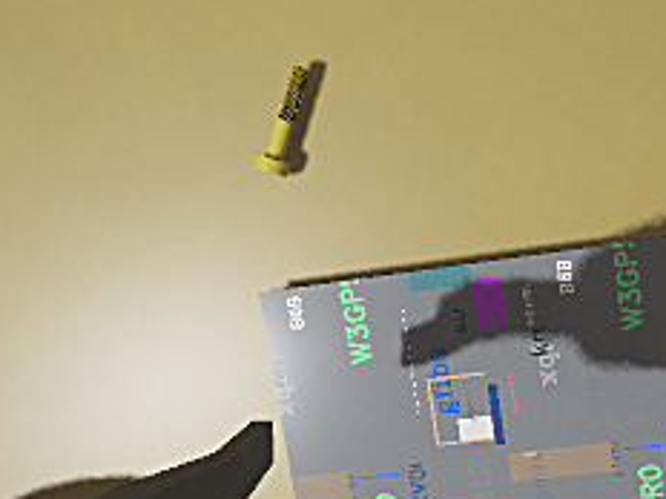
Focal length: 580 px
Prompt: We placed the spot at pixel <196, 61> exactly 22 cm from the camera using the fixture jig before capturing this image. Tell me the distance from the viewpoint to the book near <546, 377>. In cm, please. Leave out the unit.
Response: 17.8

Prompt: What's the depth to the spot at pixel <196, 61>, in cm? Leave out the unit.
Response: 22

